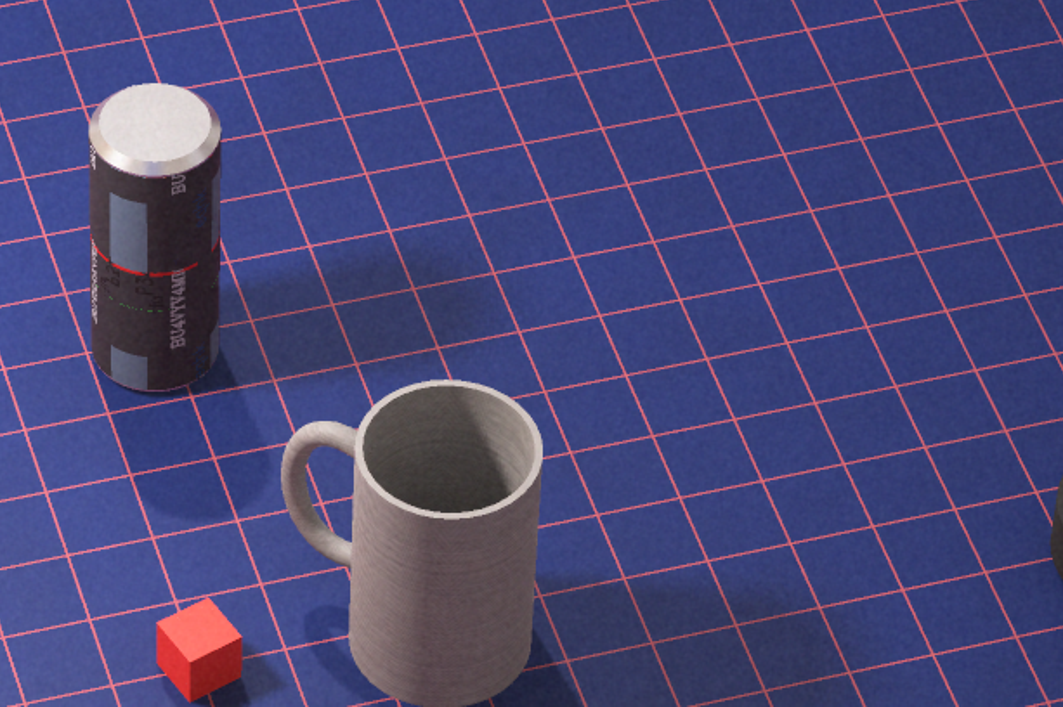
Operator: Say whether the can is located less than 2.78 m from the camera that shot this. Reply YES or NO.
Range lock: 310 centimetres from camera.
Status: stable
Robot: NO
